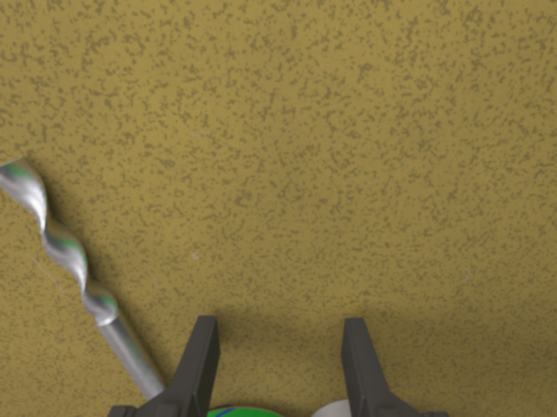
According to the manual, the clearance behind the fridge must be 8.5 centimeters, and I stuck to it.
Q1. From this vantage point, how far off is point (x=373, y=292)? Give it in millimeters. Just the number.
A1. 143

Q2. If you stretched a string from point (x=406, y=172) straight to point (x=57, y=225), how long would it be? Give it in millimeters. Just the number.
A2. 127

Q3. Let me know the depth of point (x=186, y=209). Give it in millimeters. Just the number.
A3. 122

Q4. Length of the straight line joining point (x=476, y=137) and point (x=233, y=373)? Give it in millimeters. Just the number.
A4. 150

